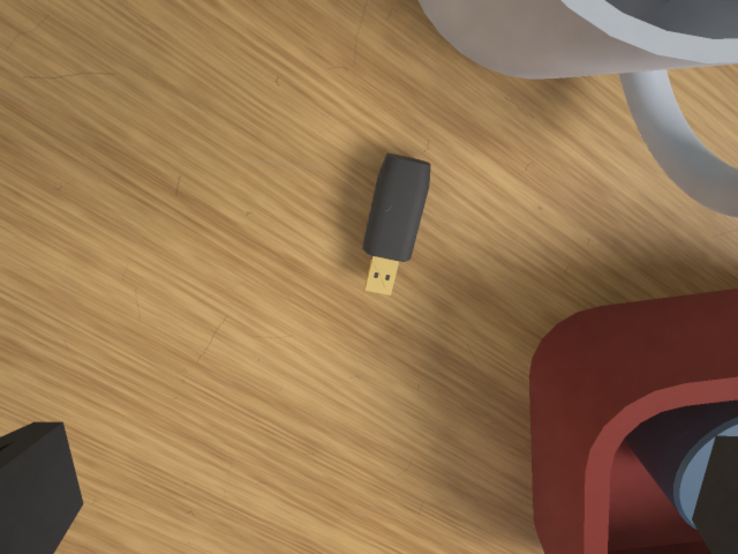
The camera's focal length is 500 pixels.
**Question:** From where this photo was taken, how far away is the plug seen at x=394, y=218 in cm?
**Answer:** 14.2 centimeters.

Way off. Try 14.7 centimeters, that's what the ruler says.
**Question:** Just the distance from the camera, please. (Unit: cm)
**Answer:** 14.7 centimeters.

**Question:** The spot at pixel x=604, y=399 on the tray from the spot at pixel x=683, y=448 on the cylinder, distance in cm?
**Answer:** 4 centimeters.

